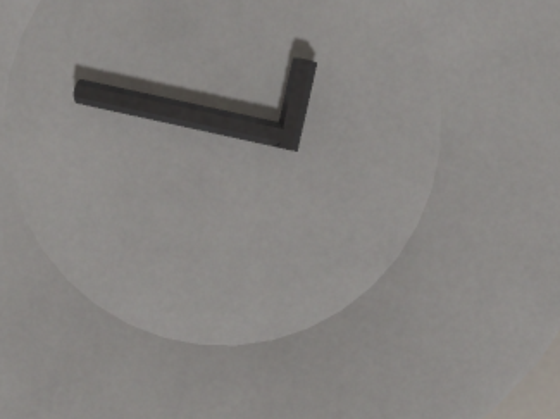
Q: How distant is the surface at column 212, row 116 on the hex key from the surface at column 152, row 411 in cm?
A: Approximately 10 centimetres.
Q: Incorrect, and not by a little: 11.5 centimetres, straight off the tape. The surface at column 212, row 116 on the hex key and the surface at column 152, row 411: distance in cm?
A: Based on your figure, 11.5 centimetres.
